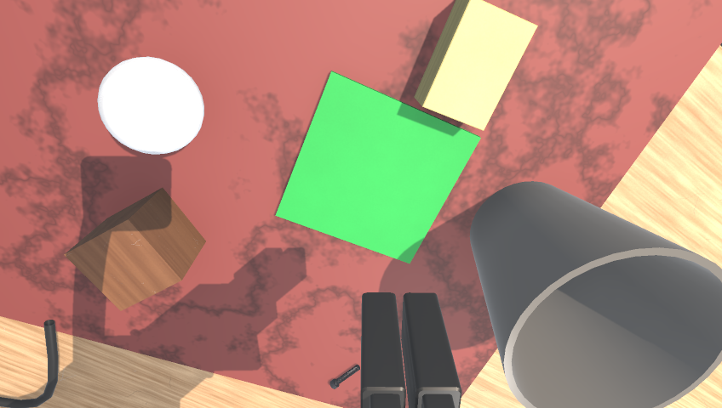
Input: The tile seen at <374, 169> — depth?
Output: 219 mm
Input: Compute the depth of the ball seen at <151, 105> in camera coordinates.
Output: 165 mm
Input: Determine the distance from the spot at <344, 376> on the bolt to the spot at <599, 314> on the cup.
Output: 165 mm
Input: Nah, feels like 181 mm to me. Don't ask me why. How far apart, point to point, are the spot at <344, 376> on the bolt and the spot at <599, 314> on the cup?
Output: 165 mm
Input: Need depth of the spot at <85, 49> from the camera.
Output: 193 mm
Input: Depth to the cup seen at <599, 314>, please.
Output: 209 mm
